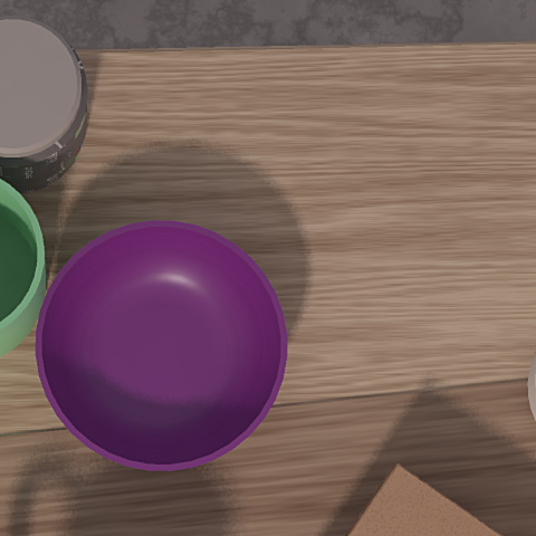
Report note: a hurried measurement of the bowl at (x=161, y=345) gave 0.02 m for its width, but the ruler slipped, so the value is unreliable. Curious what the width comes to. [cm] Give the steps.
Depth ≈ 159.7 cm
Edge pixels: (36, 345), (286, 345)
Size in the image = 286 - 36 = 250 px
Focal length ≈ 3470 px
True size = depth × size in the image / focal length = 159.7 × 250 / 3470 = 11.5 cm
